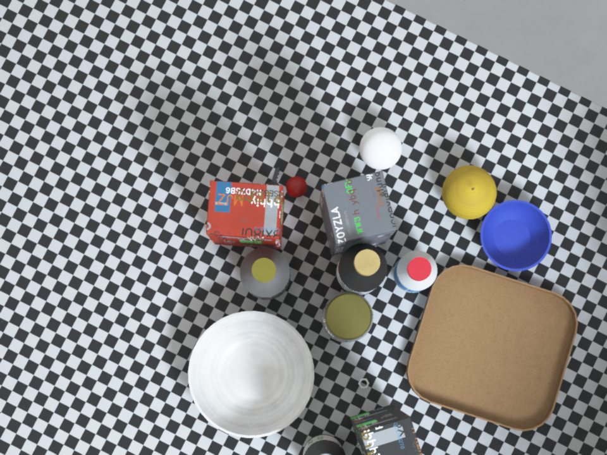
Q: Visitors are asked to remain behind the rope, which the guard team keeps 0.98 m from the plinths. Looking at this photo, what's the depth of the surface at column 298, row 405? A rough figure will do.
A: The camera sees the surface at column 298, row 405 at a depth of 1.6 m.
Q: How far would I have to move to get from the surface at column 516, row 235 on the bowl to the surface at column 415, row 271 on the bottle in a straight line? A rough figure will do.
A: The direct distance between the surface at column 516, row 235 on the bowl and the surface at column 415, row 271 on the bottle works out to 0.2 m.
